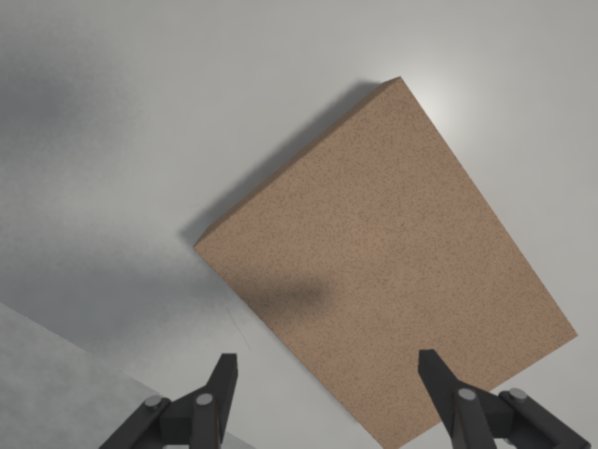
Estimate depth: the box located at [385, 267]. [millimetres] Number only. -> 223
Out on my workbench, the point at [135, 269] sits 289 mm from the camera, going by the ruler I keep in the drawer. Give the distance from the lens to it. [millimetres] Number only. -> 289
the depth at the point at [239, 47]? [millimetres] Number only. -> 247
